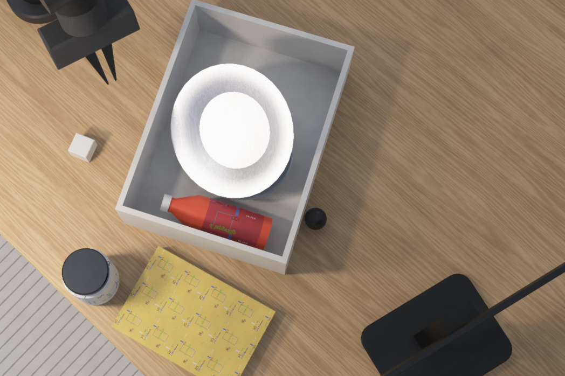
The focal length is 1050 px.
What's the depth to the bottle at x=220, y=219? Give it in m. 1.78 m
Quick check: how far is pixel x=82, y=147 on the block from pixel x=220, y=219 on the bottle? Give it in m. 0.29 m
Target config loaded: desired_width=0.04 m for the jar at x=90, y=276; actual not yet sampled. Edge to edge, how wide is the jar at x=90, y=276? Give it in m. 0.08 m
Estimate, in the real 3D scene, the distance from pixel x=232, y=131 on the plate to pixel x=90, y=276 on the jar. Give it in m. 0.34 m
